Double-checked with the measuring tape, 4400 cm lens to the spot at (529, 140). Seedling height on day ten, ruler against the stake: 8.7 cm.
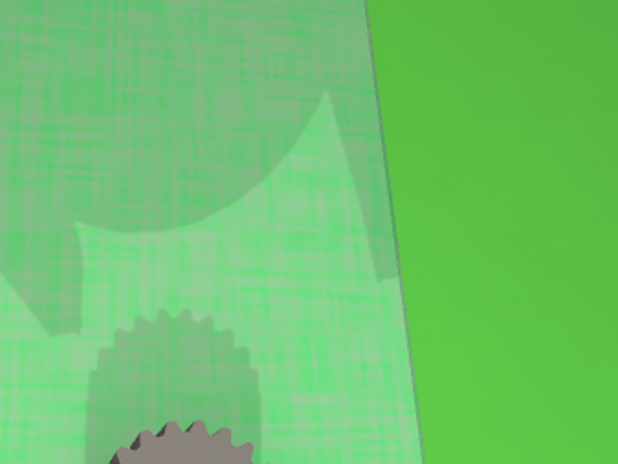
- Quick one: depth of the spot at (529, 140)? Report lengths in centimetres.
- That 4400 cm doesn't fit this picture. I'd estimate 110.2 cm.
